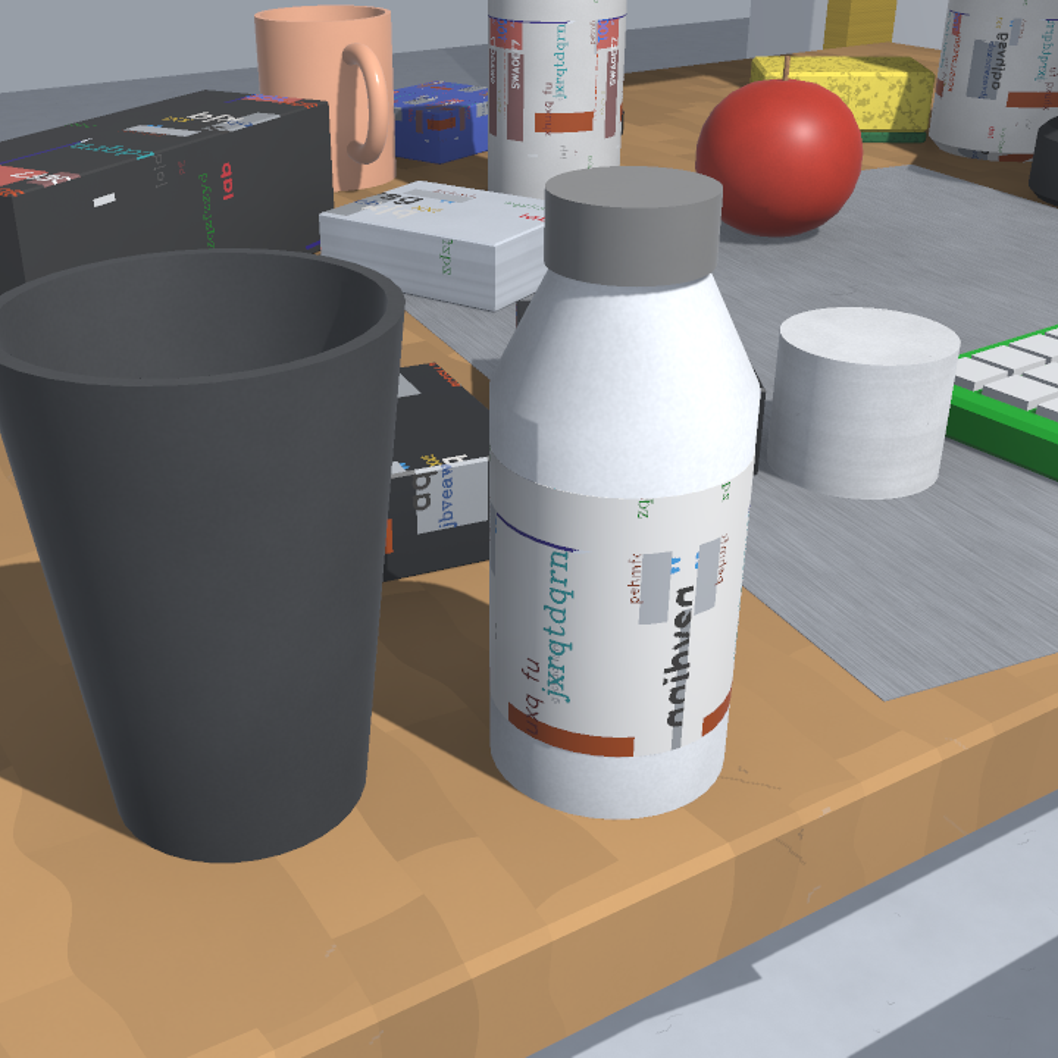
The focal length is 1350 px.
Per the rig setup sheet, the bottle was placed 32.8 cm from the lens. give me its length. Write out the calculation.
Distance = 32.8 cm (from the question)
Endpoints: (625, 166), (625, 817)
Apparent size = 817 - 166 = 651 px
Real size = distance * apparent size / focal length = 32.8 * 651 / 1350 = 15.8 cm
